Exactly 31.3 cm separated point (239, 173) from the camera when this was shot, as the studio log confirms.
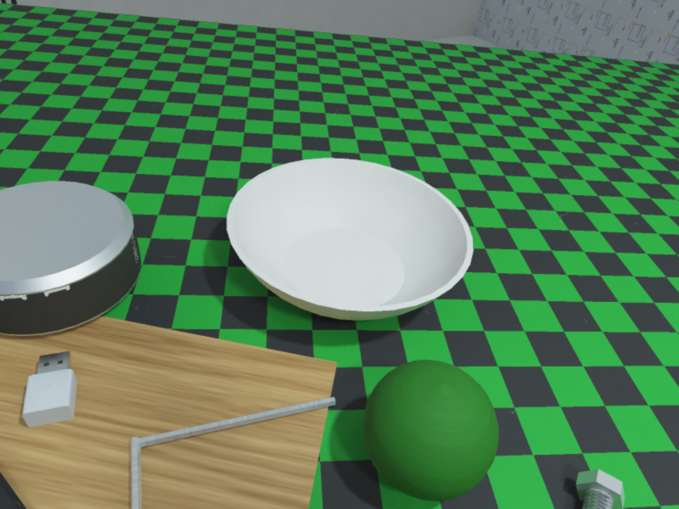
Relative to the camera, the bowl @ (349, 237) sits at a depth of 27 cm.
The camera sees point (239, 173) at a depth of 31.3 cm.
